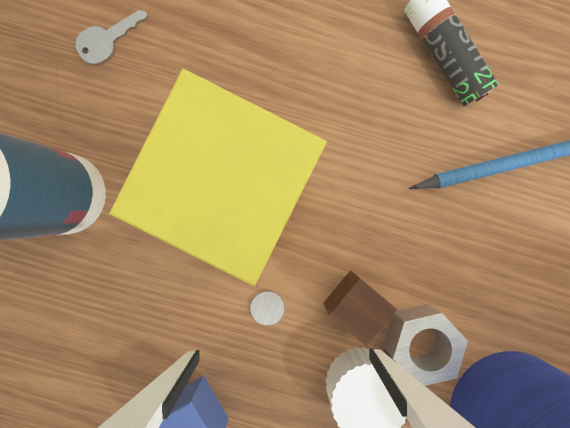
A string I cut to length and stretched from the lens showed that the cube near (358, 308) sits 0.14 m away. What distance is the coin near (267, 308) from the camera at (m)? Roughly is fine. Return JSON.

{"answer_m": 0.16}

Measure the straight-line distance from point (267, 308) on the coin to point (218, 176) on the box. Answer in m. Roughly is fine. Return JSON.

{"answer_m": 0.08}

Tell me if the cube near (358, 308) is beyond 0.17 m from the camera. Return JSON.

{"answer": false}

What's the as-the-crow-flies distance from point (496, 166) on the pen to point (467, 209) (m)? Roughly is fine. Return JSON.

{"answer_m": 0.02}

